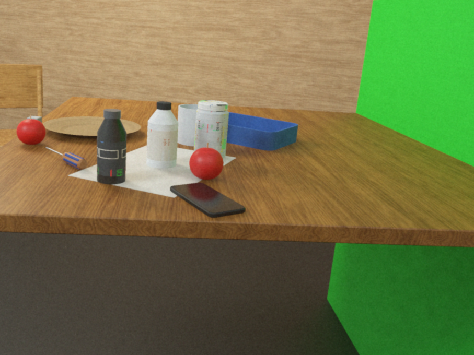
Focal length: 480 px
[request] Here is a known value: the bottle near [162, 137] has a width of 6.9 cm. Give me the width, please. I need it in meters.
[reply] 0.069 m
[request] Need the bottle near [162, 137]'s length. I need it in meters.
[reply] 0.155 m
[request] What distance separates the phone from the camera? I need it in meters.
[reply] 0.915 m
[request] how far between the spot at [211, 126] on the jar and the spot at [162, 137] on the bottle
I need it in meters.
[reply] 0.147 m
